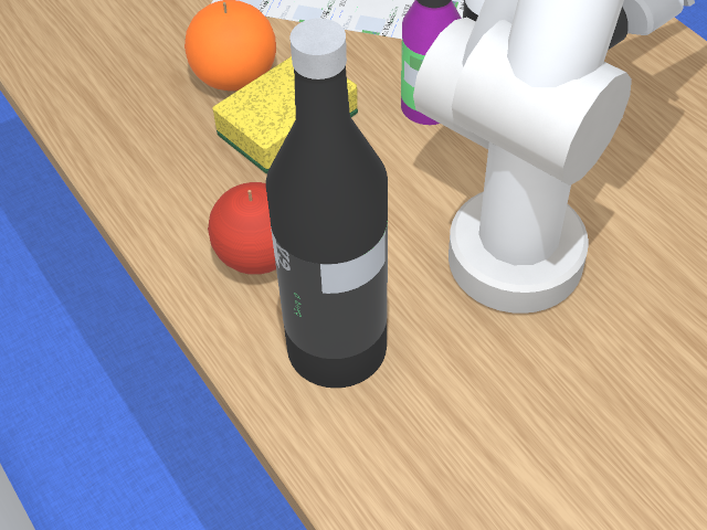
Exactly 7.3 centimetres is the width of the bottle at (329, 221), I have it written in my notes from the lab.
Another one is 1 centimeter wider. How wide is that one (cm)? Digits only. 8.3
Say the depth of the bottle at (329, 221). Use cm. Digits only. 63.9
